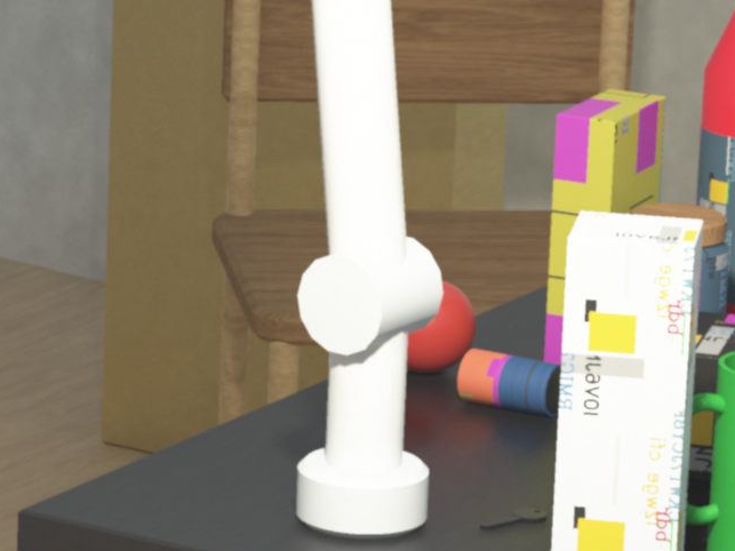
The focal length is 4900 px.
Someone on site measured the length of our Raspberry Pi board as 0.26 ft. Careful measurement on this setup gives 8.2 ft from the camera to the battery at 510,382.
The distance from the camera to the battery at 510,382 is 8.2 ft.
